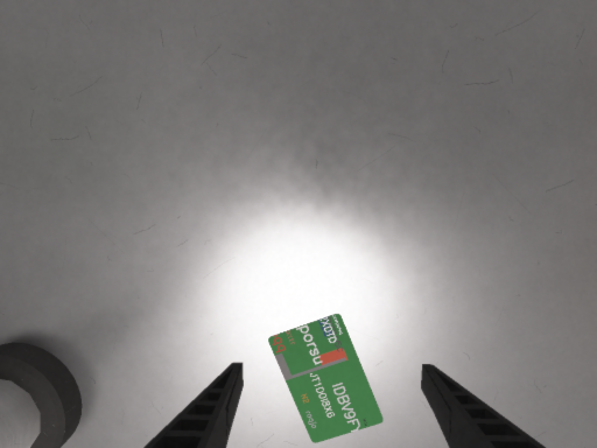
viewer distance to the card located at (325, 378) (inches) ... 9.5
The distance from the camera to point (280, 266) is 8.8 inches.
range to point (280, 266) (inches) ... 8.8
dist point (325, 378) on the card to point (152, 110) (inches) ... 8
